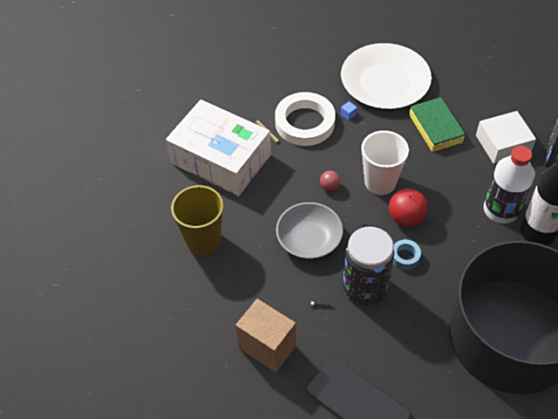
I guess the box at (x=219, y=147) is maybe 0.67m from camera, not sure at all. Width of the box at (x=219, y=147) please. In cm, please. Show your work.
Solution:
Depth ≈ 139.6 cm
Opposite edges: (178, 126), (260, 166)
Apparent size = sqrt((260 - 178)^2 + (166 - 126)^2) = 91 px
Focal length ≈ 790 px
Real size = depth * apparent size / focal length = 139.6 * 91 / 790 = 16.1 cm
